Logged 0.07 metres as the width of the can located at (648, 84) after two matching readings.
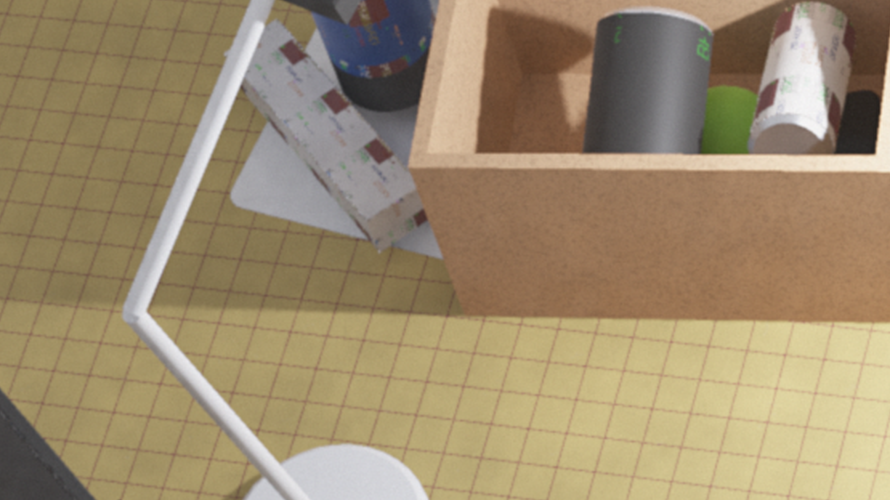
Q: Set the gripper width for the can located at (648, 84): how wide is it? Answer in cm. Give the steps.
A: Physical span ≈ 7.0 cm (from the question)
There's nothing to calculate: the width is 7.0 cm.
